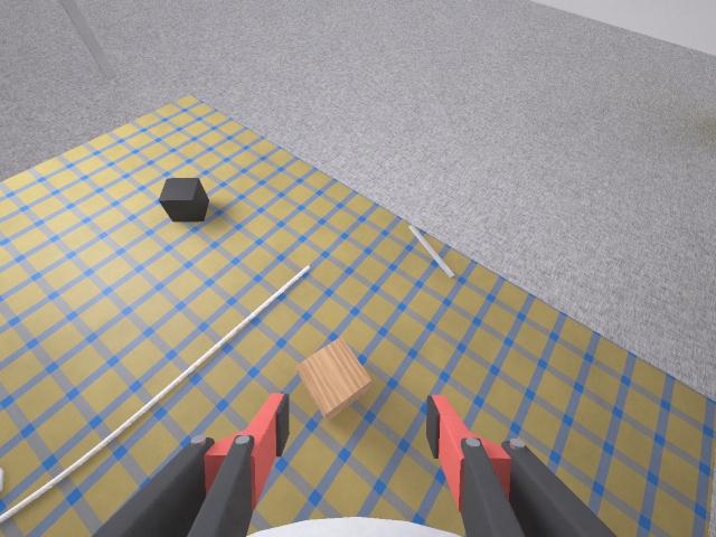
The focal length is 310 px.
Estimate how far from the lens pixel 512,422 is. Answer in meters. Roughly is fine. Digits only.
0.25
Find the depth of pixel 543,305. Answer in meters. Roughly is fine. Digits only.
0.31
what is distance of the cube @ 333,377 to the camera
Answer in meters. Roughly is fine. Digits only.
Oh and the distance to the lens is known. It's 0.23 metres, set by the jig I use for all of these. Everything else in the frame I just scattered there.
0.23
